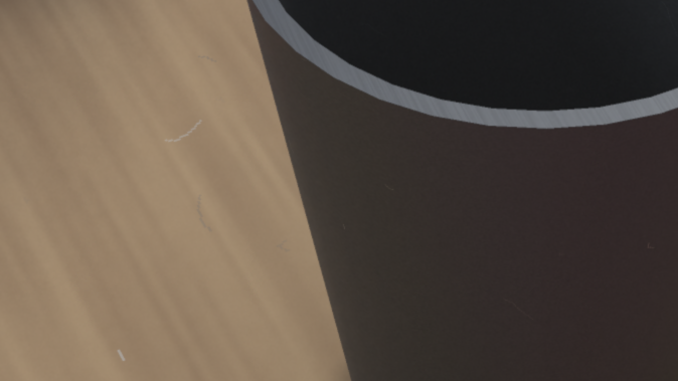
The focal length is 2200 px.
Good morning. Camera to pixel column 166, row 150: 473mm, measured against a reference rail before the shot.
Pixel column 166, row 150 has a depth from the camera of 473mm.
